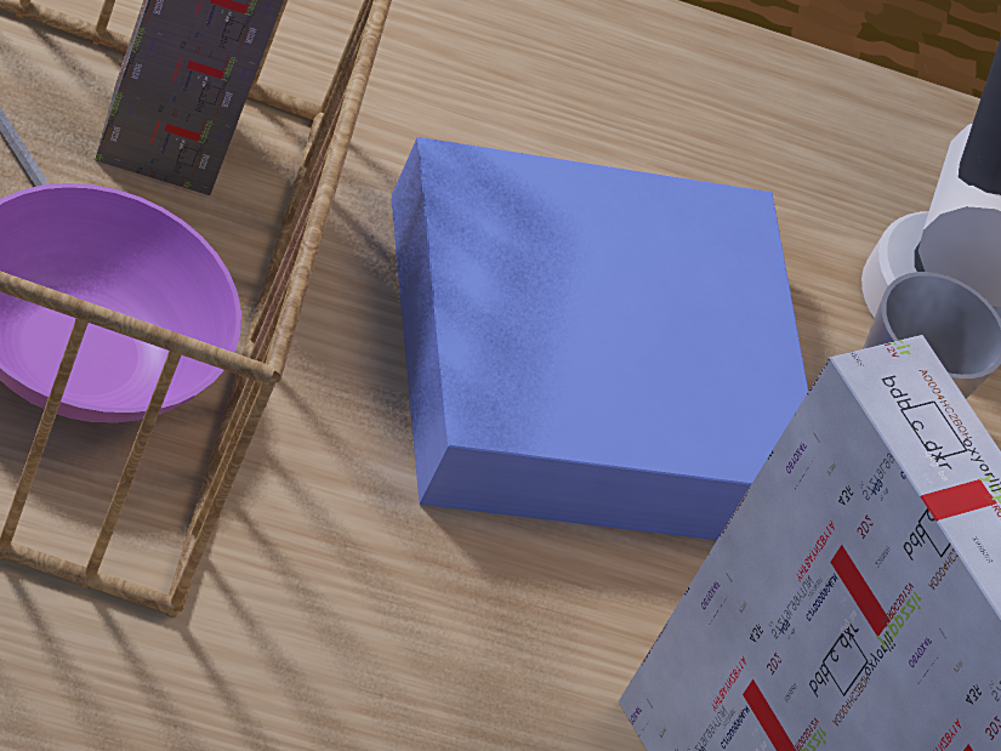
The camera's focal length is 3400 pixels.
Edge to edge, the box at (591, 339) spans 0.23 metres.
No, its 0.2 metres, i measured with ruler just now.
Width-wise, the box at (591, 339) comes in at 0.2 metres.
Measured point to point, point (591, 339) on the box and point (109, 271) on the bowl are 0.23 metres apart.
